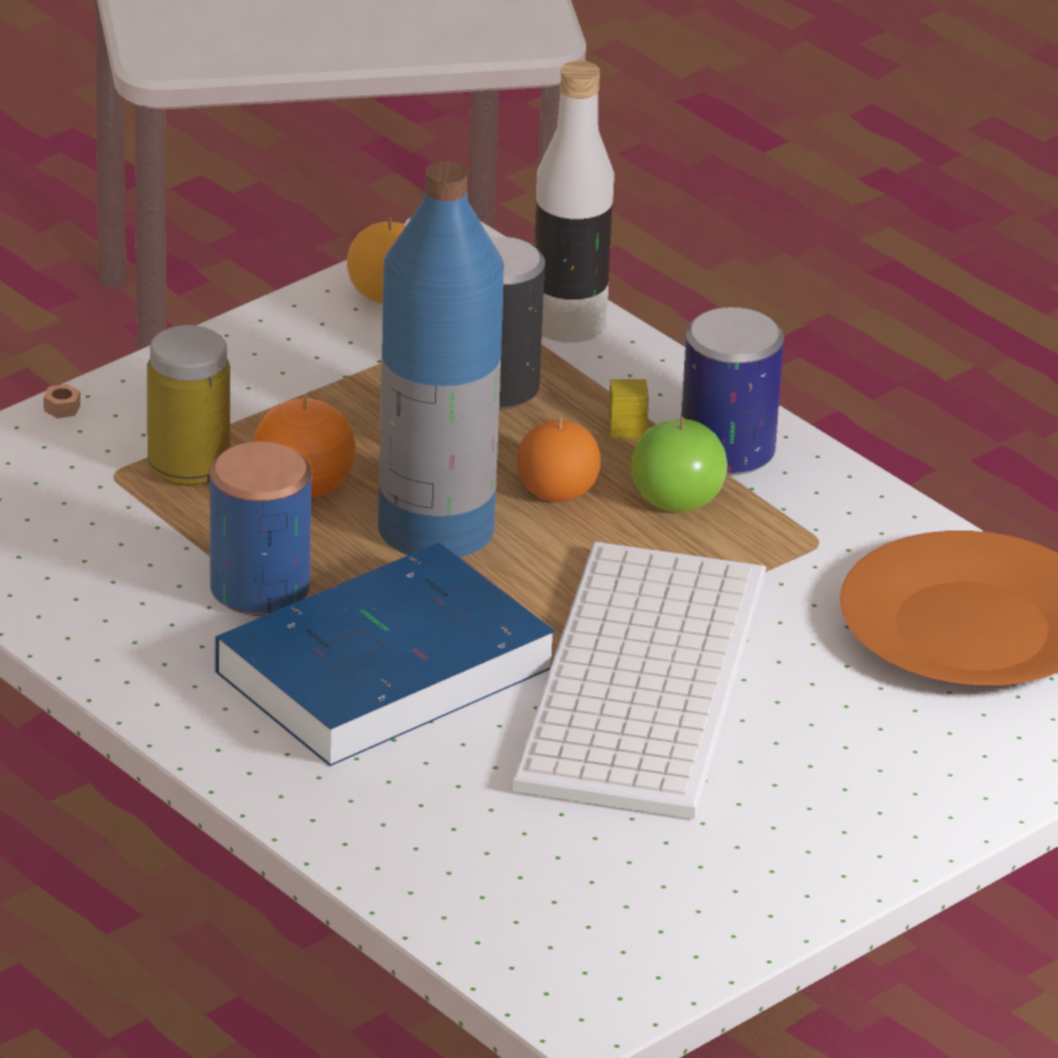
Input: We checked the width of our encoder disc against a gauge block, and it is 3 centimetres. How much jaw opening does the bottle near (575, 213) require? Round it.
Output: 6 centimetres
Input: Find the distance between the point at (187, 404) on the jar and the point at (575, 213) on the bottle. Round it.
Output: 37 centimetres
